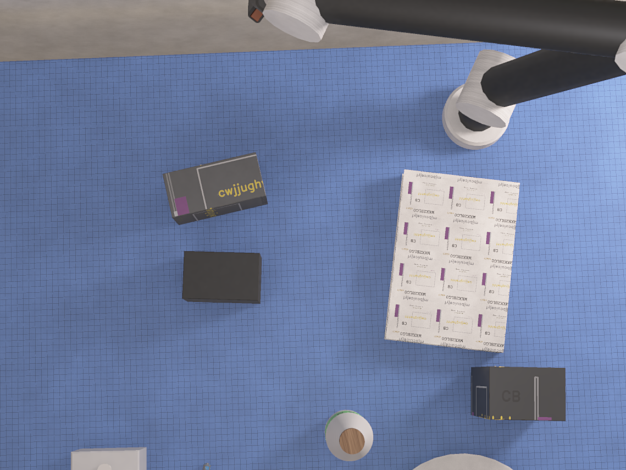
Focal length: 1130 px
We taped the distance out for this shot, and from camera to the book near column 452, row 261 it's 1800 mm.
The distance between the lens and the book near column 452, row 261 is 1800 mm.
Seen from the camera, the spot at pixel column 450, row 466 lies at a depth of 1781 mm.
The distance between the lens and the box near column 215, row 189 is 1763 mm.
